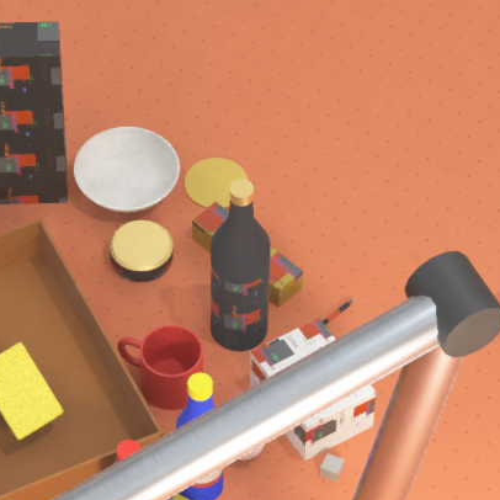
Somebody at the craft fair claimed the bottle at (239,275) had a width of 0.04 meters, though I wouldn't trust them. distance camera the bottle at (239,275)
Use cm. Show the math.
Actual size ≈ 7.4 cm
Opposite edges: (211, 264), (269, 264)
Size in pixels = 269 - 211 = 58 px
Focal length ≈ 2990 px
Depth = focal length · actual size / size in pixels = 2990 · 7.4 / 58 = 381.5 cm
